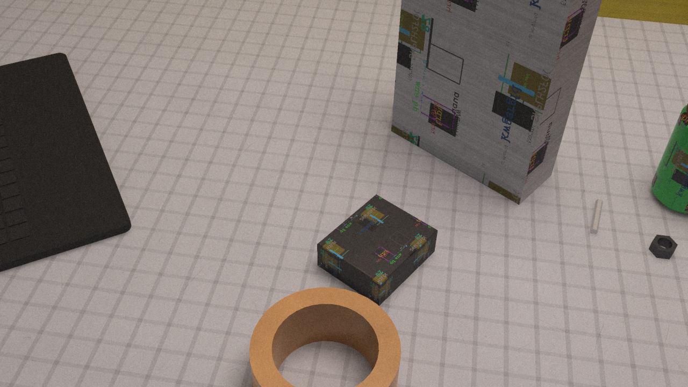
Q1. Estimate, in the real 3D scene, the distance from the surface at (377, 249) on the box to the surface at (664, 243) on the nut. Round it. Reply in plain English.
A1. They're about 26cm apart.

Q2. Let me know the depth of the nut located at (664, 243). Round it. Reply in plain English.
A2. Maybe 65cm.

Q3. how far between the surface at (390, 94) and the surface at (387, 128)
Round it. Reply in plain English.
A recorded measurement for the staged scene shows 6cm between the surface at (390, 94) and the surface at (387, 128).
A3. The stated value is 6cm.

